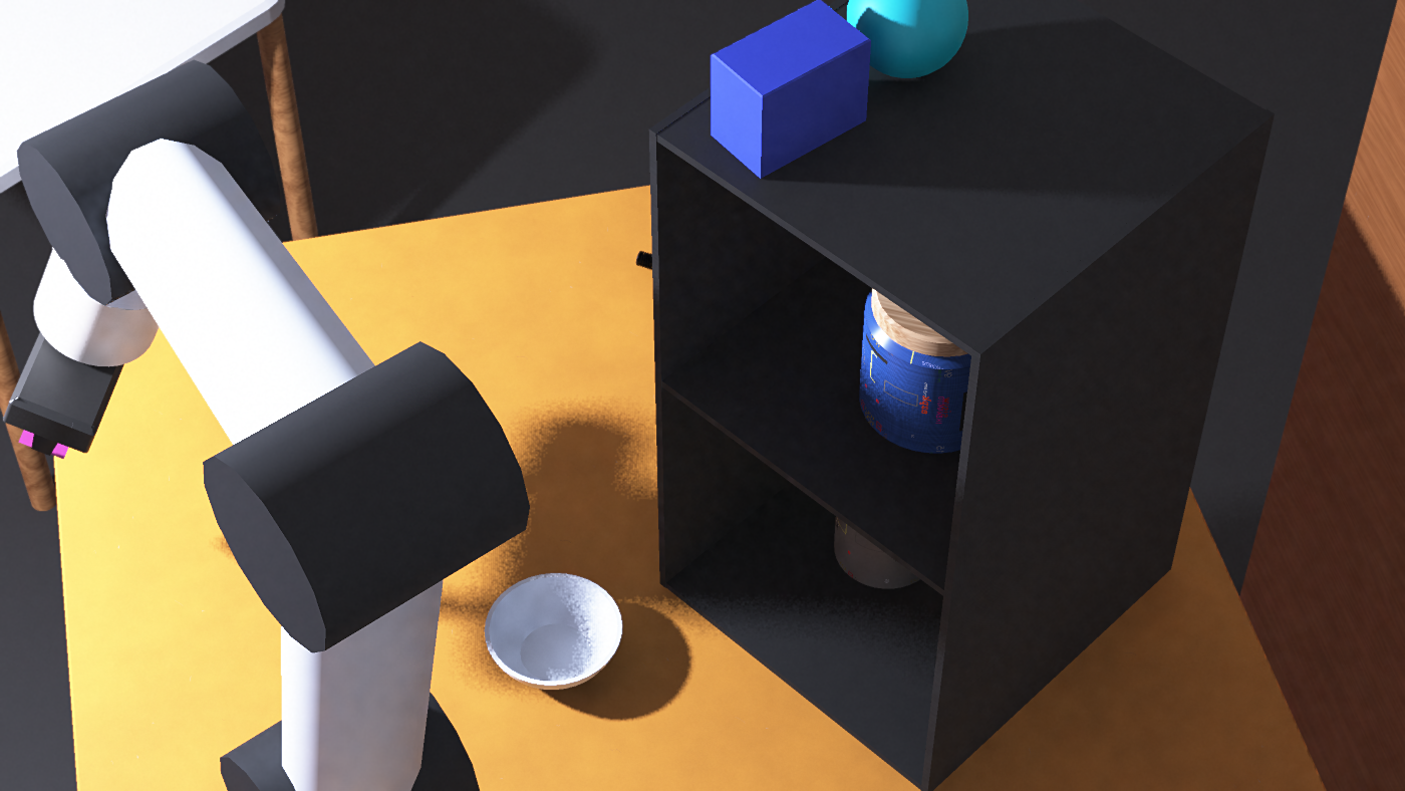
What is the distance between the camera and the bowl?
Around 1.66 m.

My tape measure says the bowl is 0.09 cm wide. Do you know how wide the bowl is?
Roughly 0.09 m. The 0.09 cm figure must have the wrong number or unit.

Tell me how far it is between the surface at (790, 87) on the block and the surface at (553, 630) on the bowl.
Around 0.49 m.

